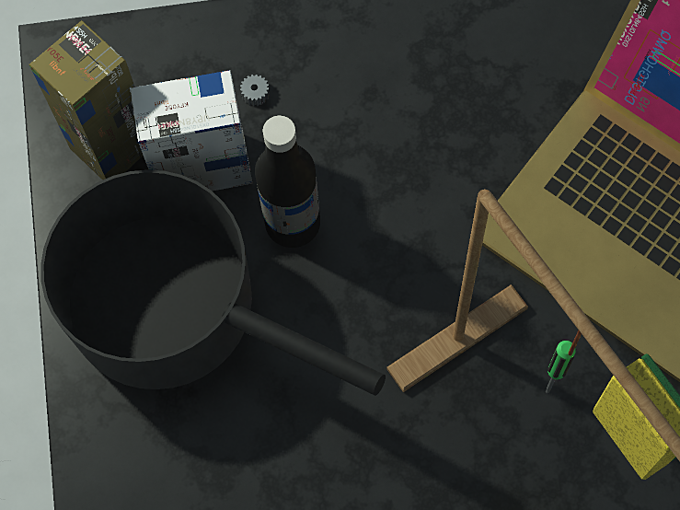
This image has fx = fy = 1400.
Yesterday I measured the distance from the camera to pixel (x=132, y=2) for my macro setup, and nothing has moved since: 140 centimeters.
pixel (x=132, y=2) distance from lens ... 140 centimeters
